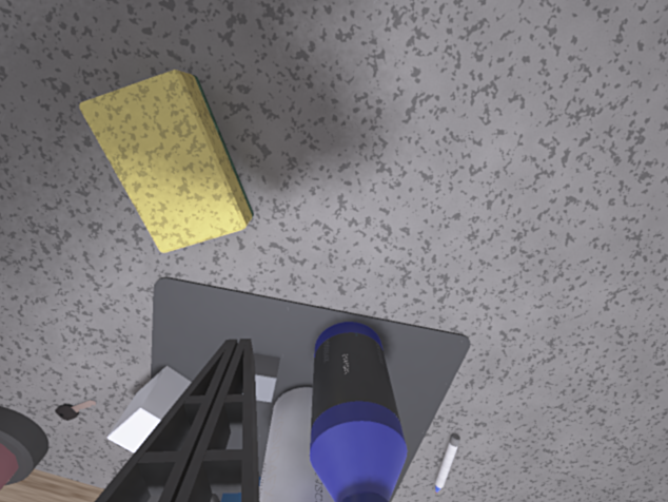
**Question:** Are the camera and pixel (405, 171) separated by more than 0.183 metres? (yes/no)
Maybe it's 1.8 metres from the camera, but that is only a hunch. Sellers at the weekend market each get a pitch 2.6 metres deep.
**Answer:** Yes

